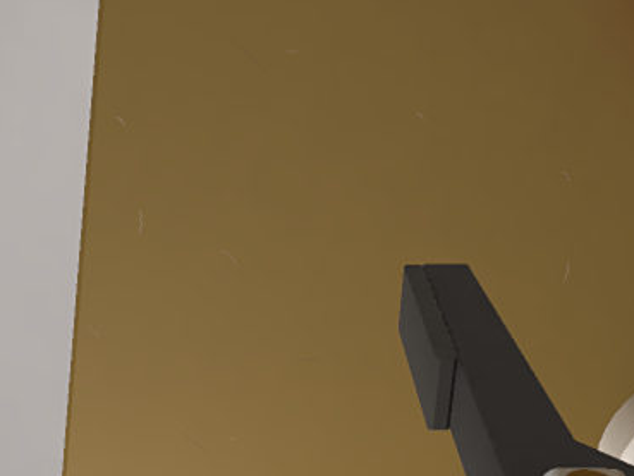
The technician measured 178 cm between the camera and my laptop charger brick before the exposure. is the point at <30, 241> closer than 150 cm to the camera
yep
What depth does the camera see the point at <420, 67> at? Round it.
~33 cm
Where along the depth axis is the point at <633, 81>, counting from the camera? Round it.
~34 cm
